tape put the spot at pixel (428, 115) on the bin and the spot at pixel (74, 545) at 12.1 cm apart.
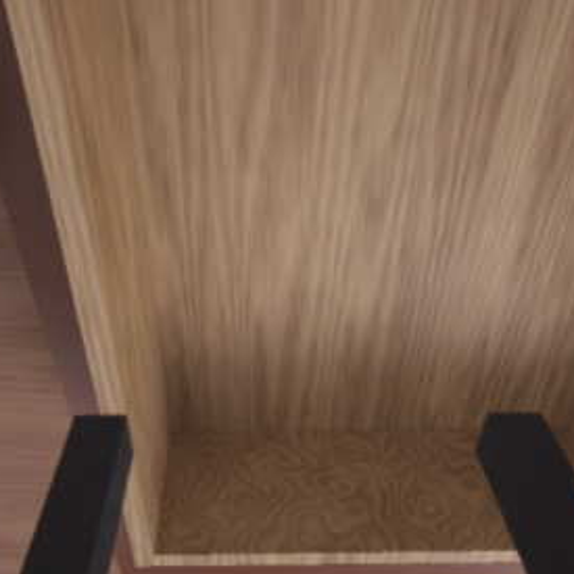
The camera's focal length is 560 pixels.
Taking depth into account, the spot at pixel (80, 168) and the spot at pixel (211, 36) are 5.2 cm apart.
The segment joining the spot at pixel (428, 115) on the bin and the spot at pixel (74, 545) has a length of 12.1 cm.
